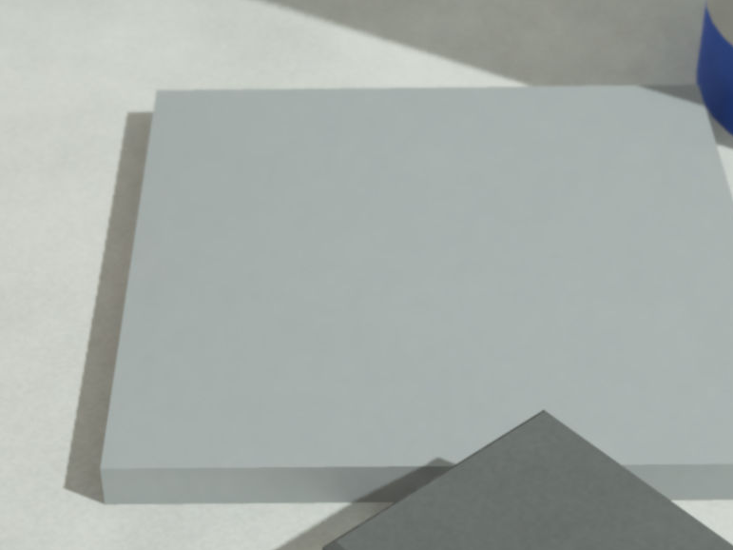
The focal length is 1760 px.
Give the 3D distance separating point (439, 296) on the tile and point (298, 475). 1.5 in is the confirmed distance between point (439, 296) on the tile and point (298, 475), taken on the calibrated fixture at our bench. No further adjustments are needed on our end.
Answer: 1.5 in
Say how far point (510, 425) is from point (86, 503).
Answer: 2.1 in
